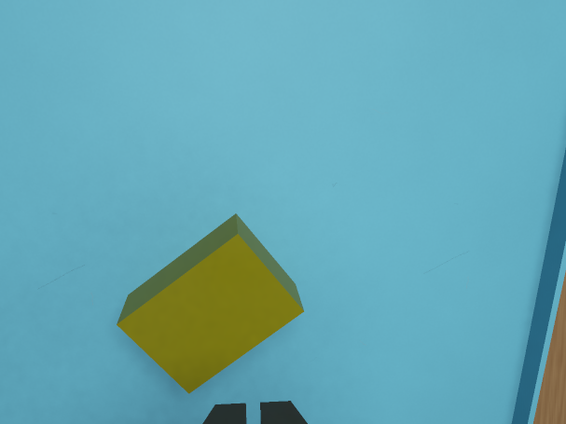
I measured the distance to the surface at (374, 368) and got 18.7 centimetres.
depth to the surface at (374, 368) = 18.7 centimetres.
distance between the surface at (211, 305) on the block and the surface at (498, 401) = 13.1 centimetres.
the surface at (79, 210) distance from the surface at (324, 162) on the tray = 8 centimetres.
